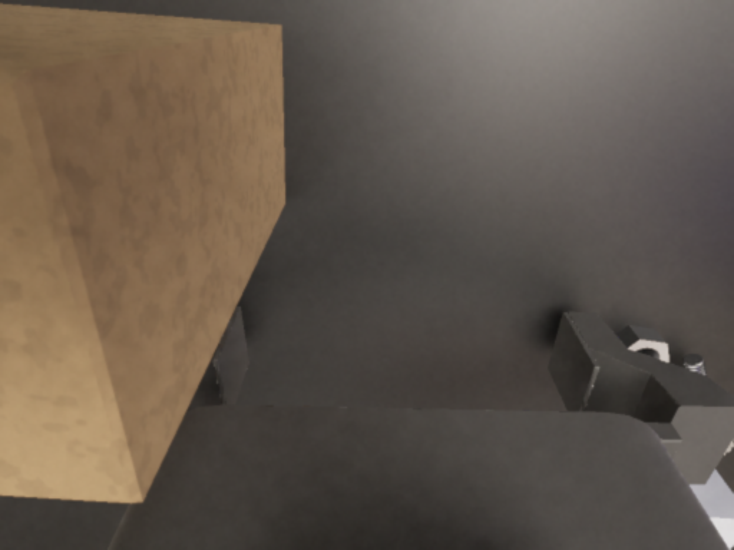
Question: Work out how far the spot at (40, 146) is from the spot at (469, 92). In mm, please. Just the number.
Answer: 111

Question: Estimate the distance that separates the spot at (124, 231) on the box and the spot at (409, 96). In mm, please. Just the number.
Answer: 97

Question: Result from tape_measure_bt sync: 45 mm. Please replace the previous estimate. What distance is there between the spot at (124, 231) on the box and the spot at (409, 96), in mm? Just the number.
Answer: 45

